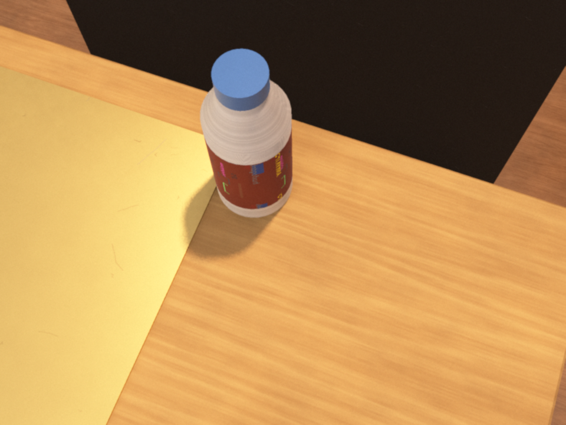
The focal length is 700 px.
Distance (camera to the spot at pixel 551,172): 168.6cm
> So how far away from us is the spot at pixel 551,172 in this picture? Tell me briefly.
Based on your figure, 168.6cm.
